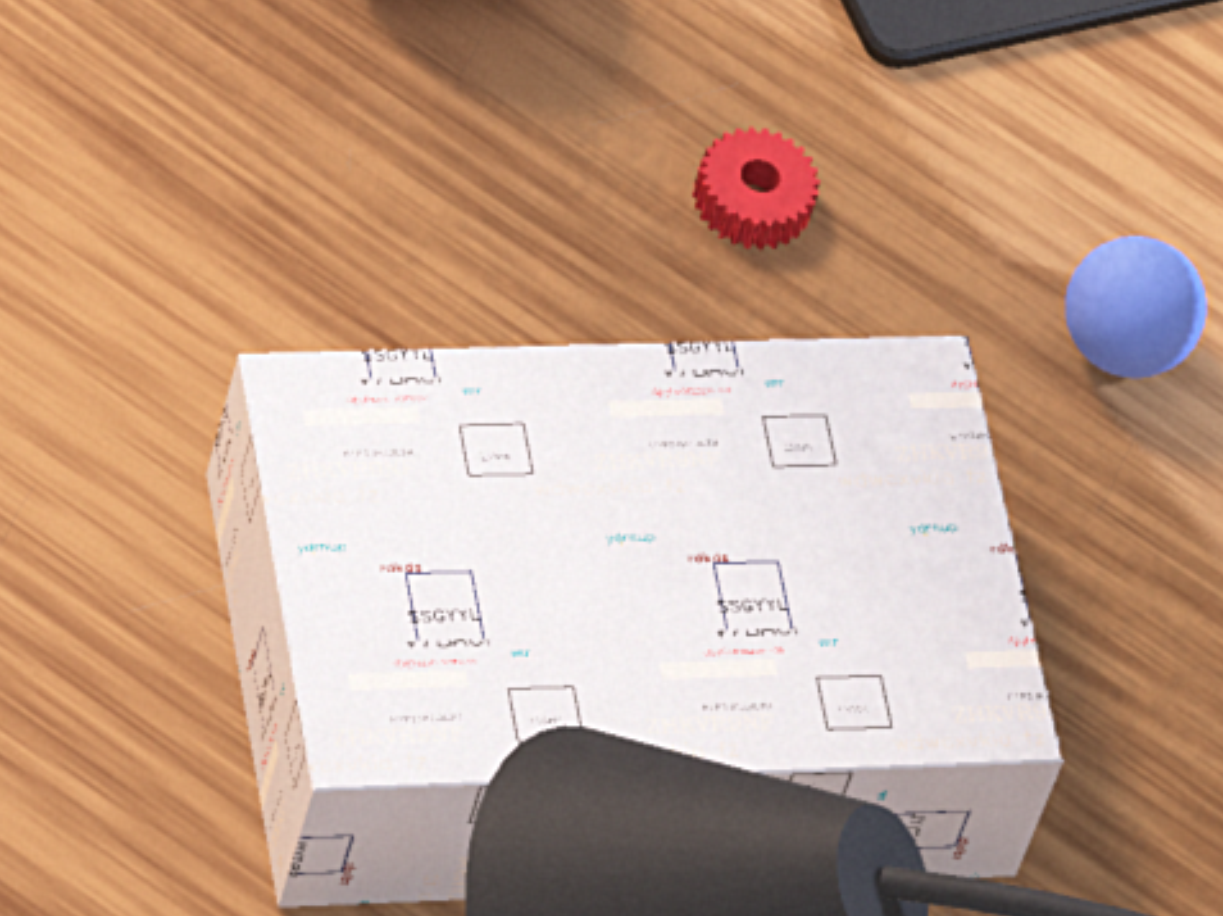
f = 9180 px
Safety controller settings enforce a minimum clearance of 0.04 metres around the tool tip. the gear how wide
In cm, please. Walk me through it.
Depth ≈ 278.3 cm
Edge pixels: (699, 169), (813, 207)
Size in pixels = sqrt((813 - 699)^2 + (207 - 169)^2) = 120 px
Real size = depth * size in pixels / focal length = 278.3 * 120 / 9180 = 3.6 cm
